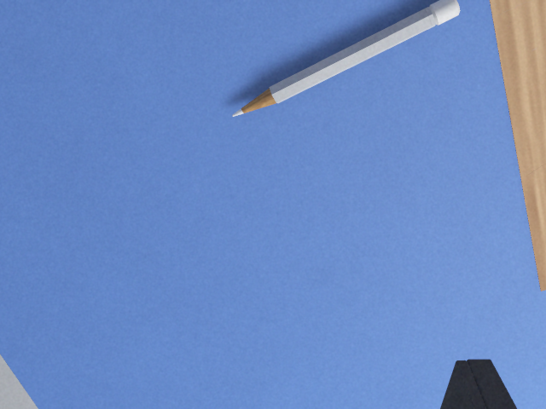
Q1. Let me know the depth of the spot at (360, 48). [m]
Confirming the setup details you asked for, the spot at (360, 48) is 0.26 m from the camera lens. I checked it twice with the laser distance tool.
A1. 0.26

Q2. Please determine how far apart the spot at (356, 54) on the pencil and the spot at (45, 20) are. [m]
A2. 0.15

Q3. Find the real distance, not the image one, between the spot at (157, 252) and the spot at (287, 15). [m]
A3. 0.17

